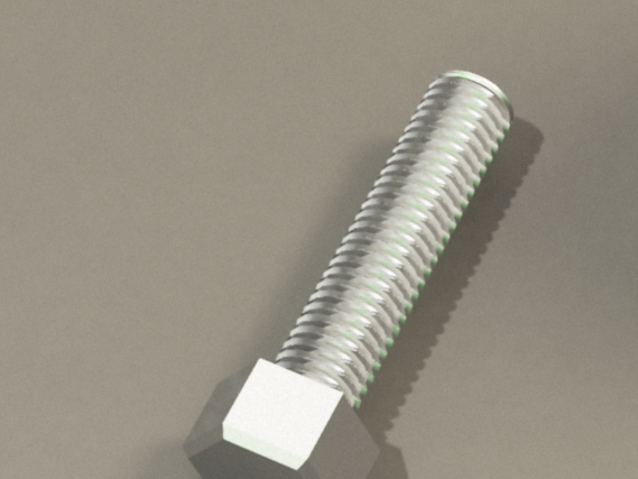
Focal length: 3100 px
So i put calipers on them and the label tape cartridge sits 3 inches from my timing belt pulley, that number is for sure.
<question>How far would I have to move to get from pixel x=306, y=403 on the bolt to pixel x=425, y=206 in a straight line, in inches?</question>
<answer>1.9 inches</answer>
